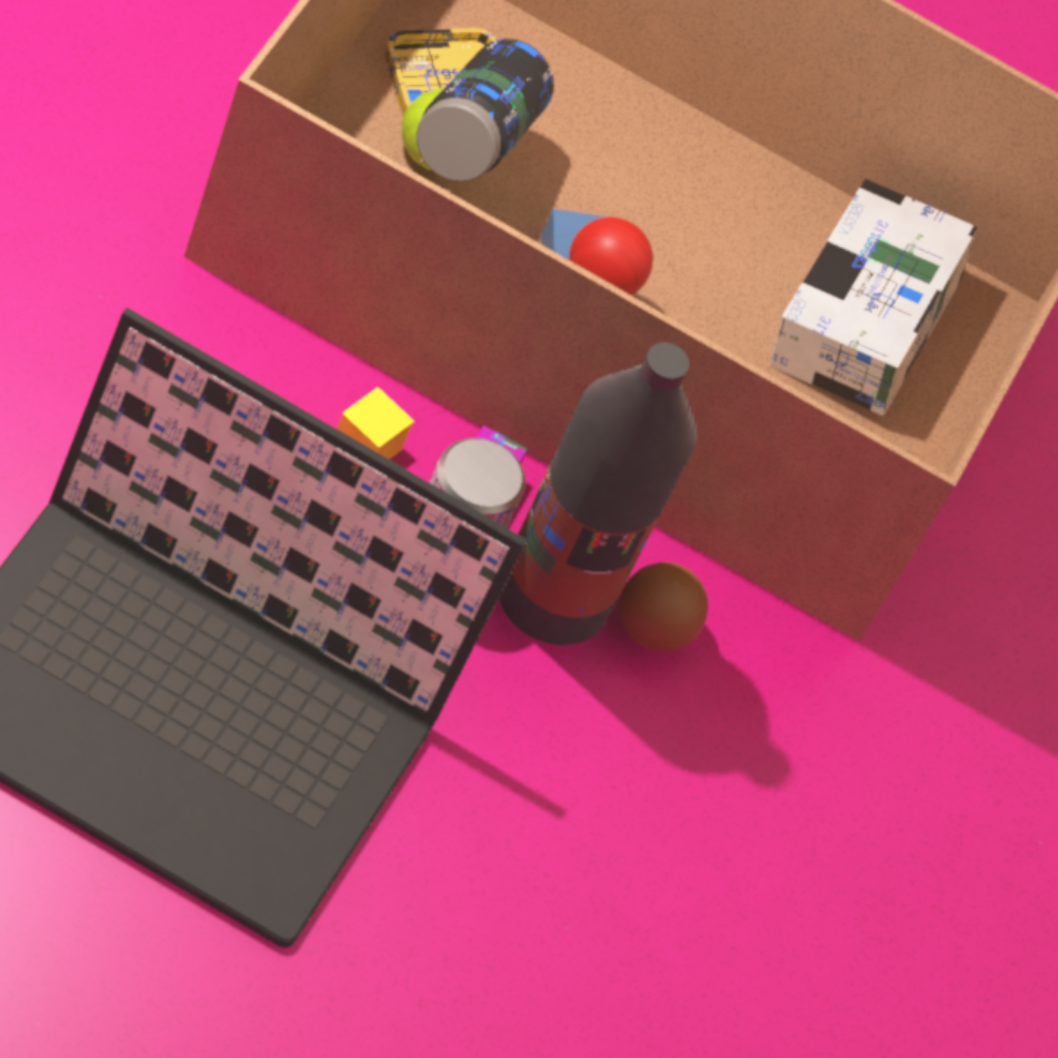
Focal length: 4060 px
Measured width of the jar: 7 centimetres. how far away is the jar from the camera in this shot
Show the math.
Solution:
Actual span = 7.0 cm (as stated)
Edge pixels: (452, 80), (517, 140)
Apparent span = √((517 − 452)² + (140 − 80)²) = 88 px
Distance = focal length × actual span / apparent span = 4060 × 7.0 / 88 = 323.0 cm
